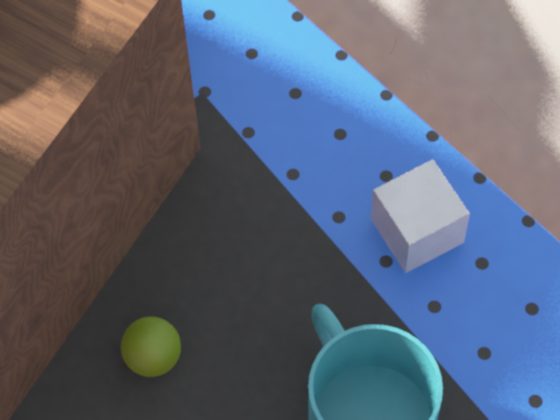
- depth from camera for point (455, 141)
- That's 1705 millimeters.
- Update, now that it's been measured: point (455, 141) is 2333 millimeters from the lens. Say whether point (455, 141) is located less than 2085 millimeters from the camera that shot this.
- no
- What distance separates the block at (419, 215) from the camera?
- It's 1622 millimeters away.
